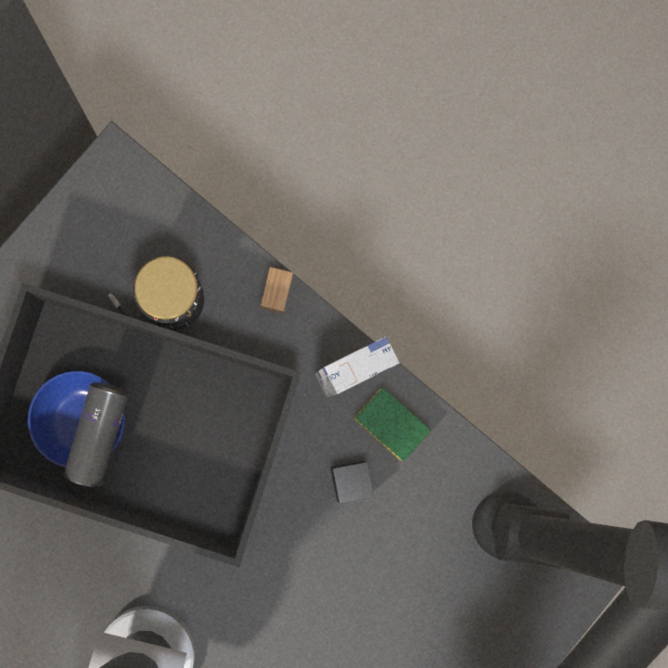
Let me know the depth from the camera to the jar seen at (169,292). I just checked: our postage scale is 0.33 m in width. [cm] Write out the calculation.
Actual size ≈ 9.8 cm
Opposite edges: (143, 265), (196, 318)
Apparent size = √((196 - 143)² + (318 - 265)²) = 75 px
Focal length ≈ 1010 px
Distance from the camera = focal length × actual size / apparent size = 1010 × 9.8 / 75 = 132.0 cm
